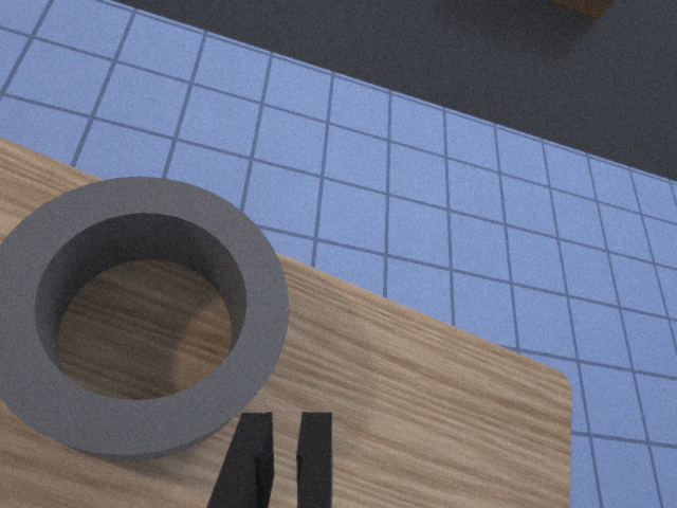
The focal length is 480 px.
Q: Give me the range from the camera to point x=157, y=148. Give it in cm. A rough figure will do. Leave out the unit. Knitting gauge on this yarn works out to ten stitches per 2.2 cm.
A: 27
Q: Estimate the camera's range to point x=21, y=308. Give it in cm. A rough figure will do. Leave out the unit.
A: 17
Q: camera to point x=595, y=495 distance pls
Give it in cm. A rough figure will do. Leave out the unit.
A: 27
